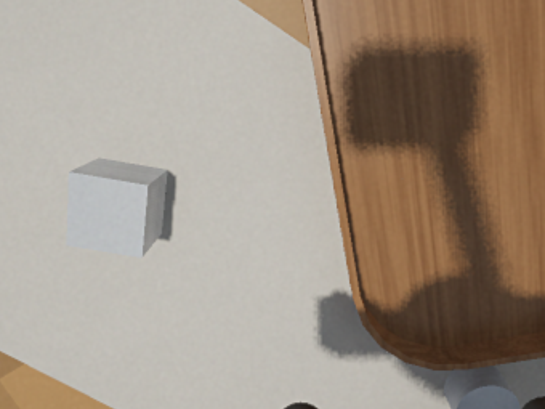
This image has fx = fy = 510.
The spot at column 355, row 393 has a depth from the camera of 25.3 centimeters.
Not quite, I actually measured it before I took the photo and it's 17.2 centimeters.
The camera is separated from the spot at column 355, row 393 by 17.2 centimeters.
